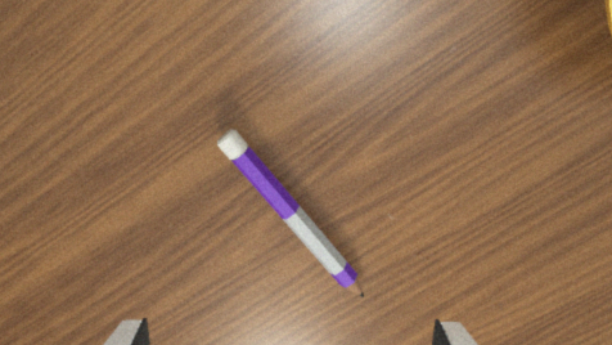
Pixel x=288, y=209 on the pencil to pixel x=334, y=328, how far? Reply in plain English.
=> I get 7 cm.
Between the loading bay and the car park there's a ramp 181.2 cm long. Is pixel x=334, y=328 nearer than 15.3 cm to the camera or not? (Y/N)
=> N
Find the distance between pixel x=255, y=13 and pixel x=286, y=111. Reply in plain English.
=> Estimated: 3.8 cm.
